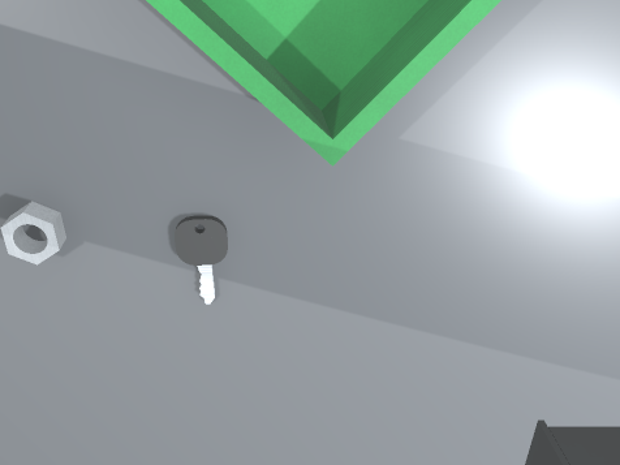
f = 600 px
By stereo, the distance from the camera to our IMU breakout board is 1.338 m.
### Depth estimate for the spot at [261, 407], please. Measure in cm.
about 27.6 cm

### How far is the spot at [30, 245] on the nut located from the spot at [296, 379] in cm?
about 12.7 cm

